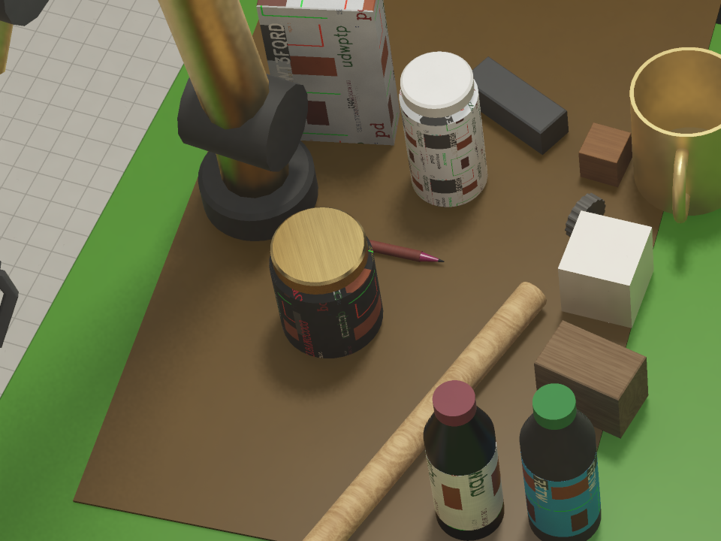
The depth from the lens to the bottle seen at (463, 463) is 2.1 m.
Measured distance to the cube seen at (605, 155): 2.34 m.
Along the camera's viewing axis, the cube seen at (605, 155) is 2.34 m out.
